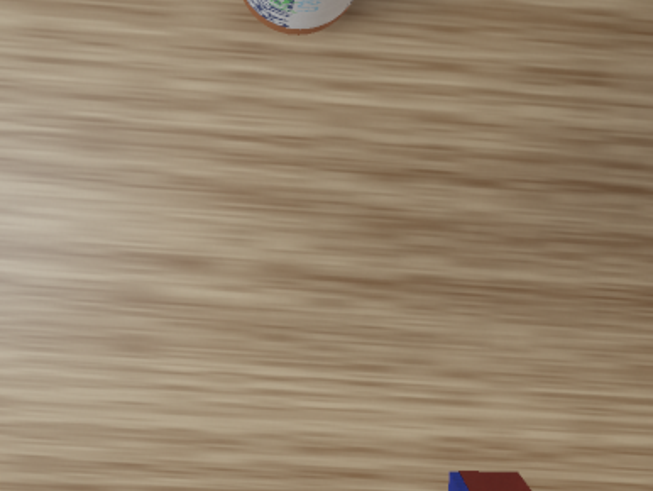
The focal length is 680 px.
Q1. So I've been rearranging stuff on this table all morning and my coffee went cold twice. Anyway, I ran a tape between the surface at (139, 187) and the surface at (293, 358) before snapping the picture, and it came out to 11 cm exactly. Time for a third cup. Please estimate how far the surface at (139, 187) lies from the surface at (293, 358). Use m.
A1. 0.11

